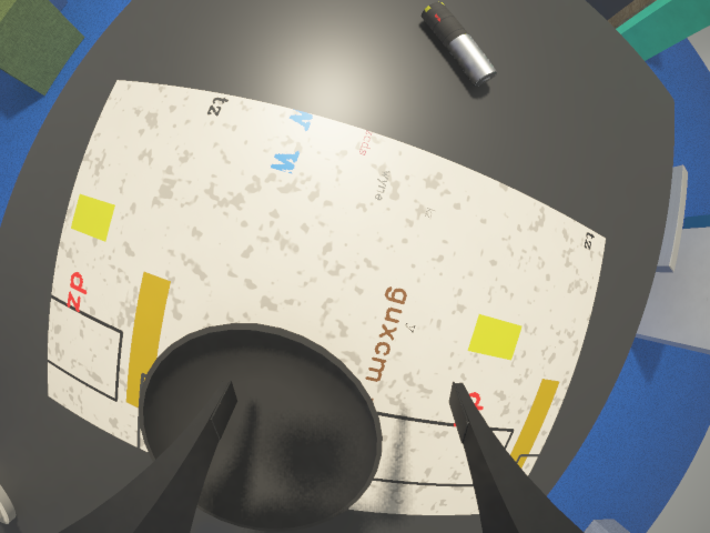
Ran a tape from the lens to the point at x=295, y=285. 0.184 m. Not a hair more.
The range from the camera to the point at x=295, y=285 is 0.184 m.
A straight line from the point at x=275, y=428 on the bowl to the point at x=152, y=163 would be 0.188 m long.
